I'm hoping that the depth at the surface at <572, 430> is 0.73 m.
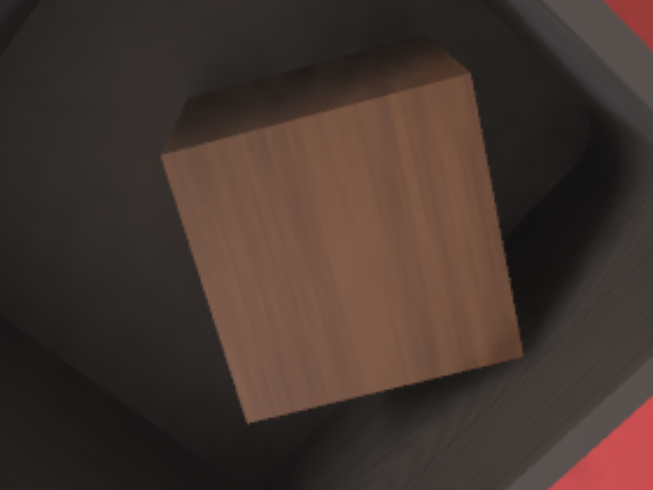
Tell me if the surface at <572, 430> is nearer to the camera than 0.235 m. yes
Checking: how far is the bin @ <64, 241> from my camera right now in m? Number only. 0.236
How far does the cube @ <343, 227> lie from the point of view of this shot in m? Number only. 0.179
